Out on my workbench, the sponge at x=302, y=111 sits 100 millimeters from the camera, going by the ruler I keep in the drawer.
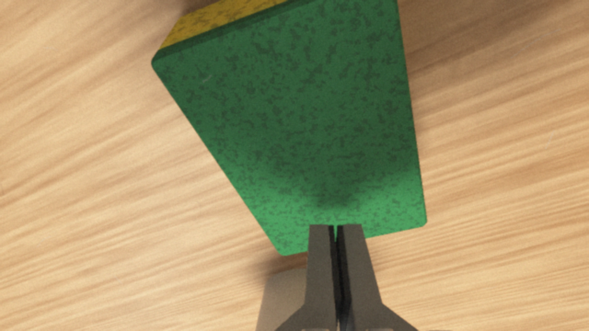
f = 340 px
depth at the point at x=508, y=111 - 139 millimeters
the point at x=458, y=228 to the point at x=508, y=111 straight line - 78 millimeters
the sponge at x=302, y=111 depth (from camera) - 100 millimeters
